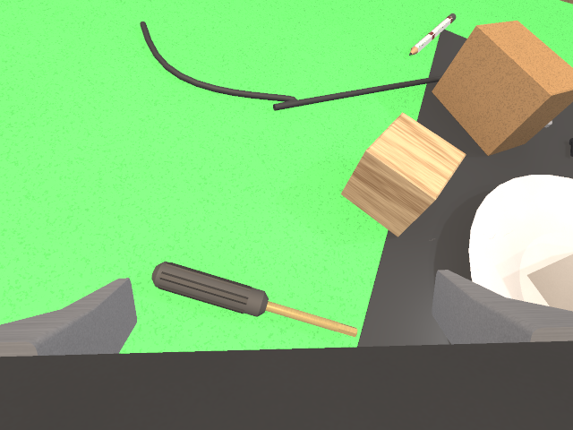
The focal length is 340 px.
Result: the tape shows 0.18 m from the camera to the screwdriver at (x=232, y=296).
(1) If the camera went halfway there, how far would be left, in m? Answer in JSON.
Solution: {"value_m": 0.09}
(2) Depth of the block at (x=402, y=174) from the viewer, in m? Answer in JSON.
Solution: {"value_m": 0.2}
